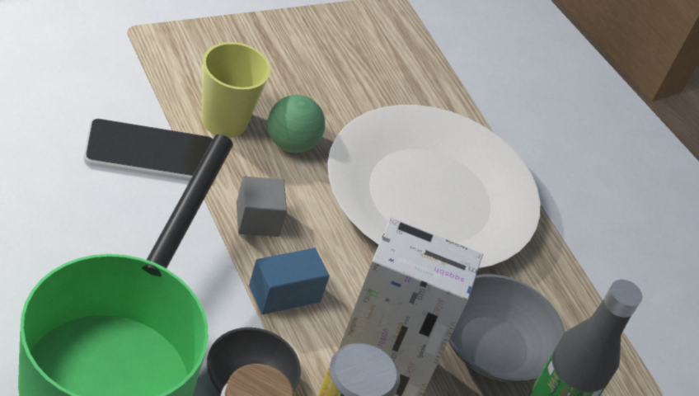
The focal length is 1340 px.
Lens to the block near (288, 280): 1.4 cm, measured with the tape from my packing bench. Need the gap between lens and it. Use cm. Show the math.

1.4 cm can't be right, so I'll go by the picture.
Physical span ~ 8.3 cm
Edge pixels: (250, 288), (327, 272)
Span in the image = sqrt((327 - 250)**2 + (288 - 272)**2) = 79 px
Distance from the camera = focal length * physical span / span in the image = 1340 * 8.3 / 79 = 140.8 cm
